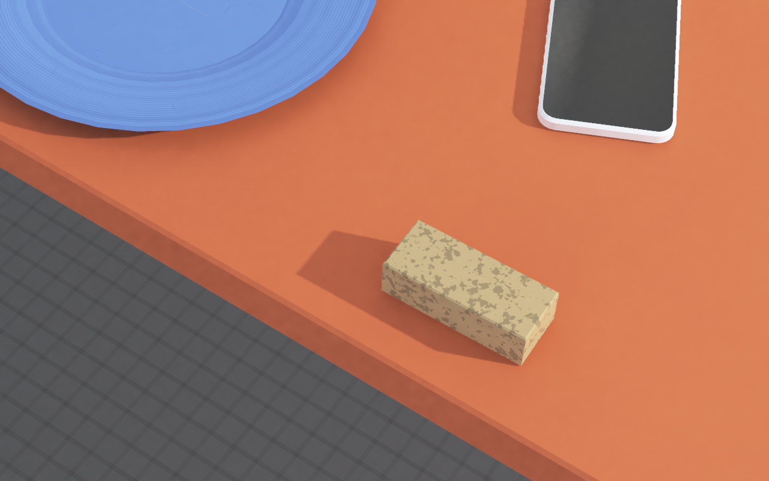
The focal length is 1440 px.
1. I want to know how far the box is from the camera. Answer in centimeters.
I'd estimate 64.3 centimetres.
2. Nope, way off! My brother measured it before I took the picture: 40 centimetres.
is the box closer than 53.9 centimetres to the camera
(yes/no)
Yes.
